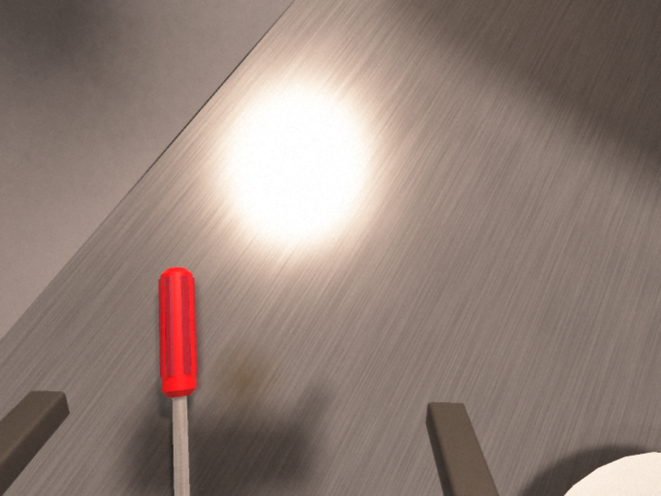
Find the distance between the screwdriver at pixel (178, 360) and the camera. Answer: 210 millimeters
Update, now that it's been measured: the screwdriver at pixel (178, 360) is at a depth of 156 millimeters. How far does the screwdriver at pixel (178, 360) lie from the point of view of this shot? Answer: 156 millimeters
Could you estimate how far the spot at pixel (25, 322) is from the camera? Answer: 162 millimeters
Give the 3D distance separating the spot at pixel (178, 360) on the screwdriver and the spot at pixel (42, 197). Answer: 610 millimeters
